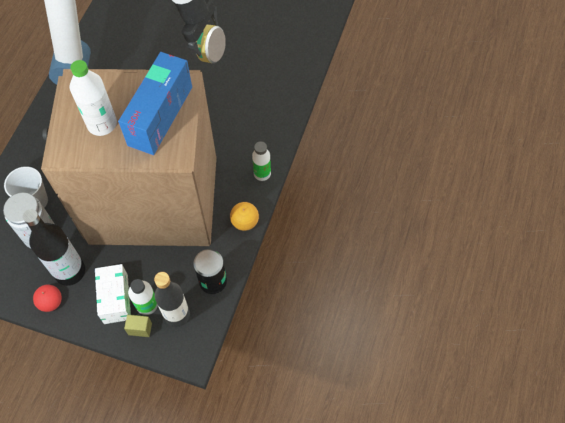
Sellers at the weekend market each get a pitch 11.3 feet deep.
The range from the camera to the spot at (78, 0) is 9.8 feet.
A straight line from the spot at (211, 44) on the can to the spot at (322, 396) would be 3.8 feet long.
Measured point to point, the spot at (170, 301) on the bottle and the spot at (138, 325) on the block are 0.5 feet apart.
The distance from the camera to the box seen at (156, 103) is 4.7 feet.
